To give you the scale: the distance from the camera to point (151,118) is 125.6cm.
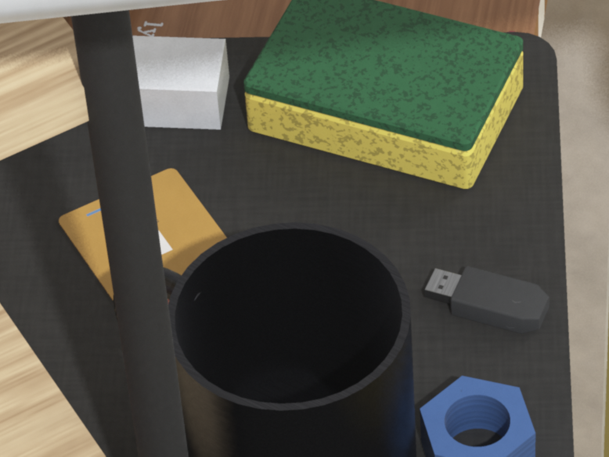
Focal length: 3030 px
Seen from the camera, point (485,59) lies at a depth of 123.6cm.
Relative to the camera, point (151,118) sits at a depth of 125.6cm.
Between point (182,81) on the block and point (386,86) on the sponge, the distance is 8.5cm.
